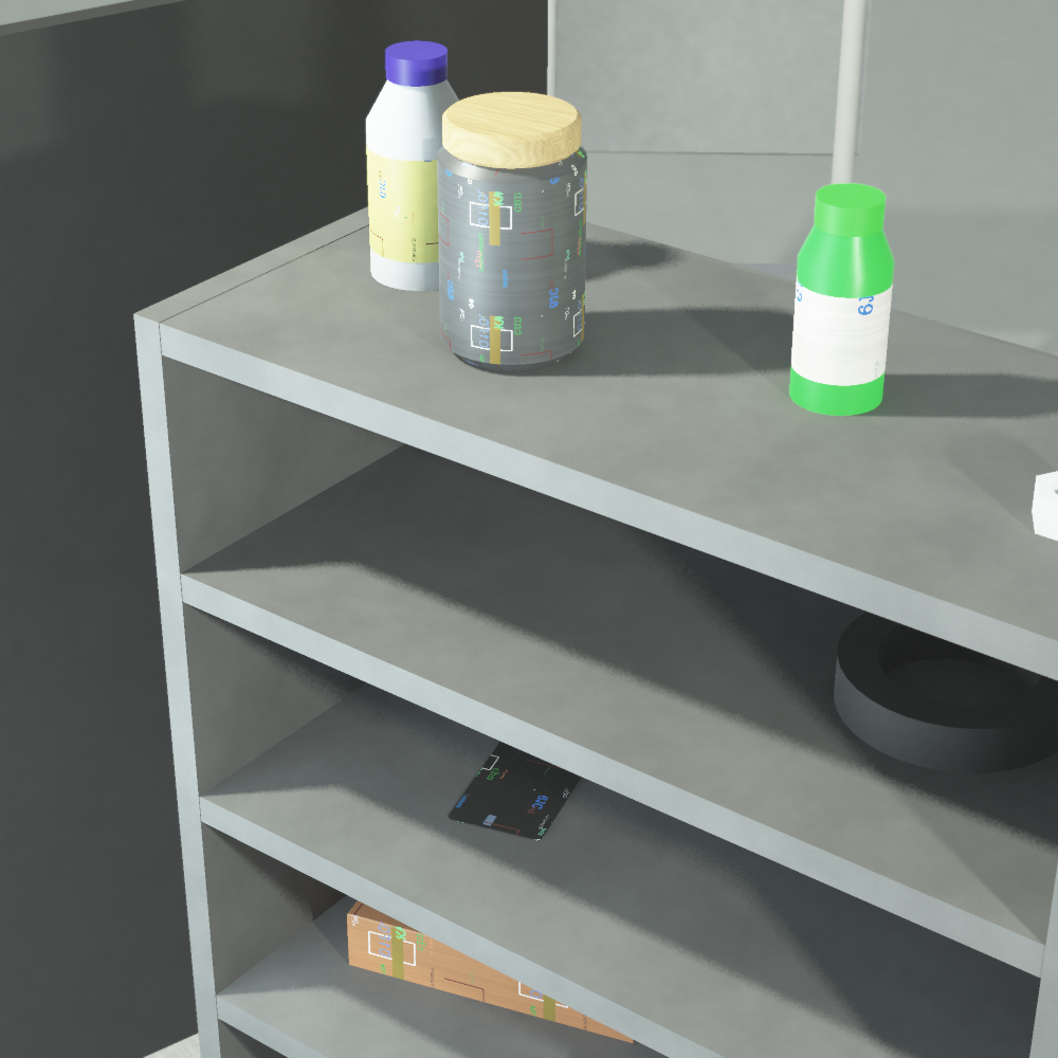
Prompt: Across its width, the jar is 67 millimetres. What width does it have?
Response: 67 millimetres

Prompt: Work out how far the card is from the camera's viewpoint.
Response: approximately 1260 millimetres

